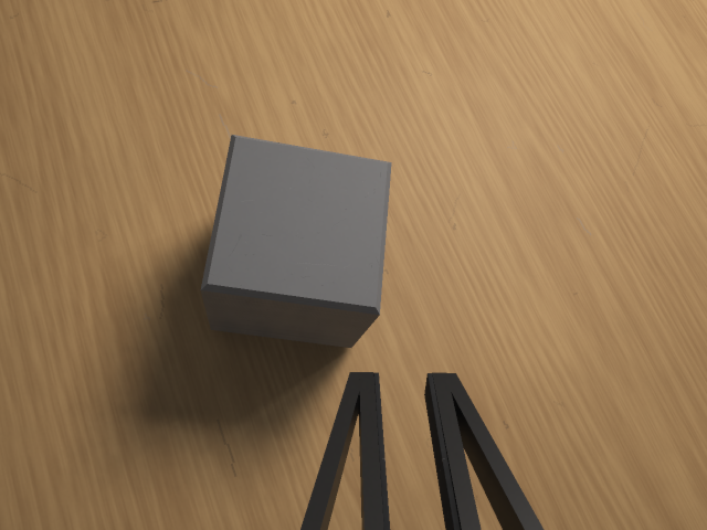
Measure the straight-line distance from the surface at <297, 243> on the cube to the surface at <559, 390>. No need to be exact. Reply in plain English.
The distance is about 11 cm.
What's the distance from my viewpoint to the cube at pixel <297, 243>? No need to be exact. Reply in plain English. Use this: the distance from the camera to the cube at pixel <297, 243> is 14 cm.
The camera is 14 cm from the cube at pixel <297, 243>.
